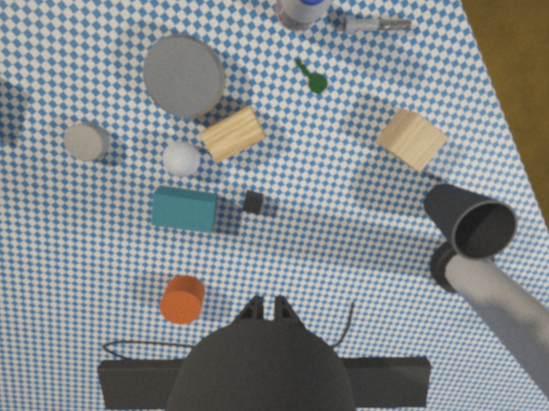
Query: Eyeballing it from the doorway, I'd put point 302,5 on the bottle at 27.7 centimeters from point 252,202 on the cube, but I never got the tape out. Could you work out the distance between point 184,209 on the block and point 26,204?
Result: 20.8 centimeters.
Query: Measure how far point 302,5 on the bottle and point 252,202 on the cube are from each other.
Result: 22.7 centimeters.
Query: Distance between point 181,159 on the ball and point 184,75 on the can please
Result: 9 centimeters.
